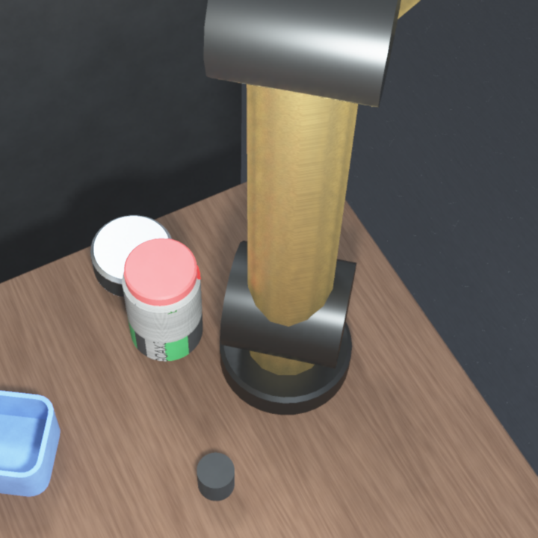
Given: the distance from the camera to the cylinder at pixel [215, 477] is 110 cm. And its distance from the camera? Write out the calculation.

Depth ≈ 110.0 cm (as stated)
Answer: 110.0 cm
